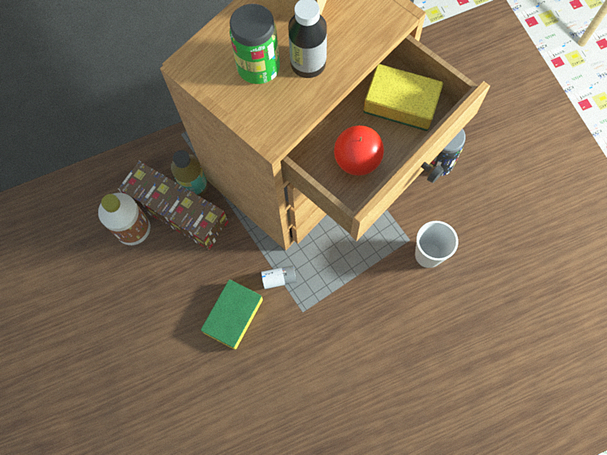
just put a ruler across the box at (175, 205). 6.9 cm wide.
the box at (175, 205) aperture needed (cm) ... 6.9
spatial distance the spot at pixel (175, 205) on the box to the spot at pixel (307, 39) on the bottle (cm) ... 46.1
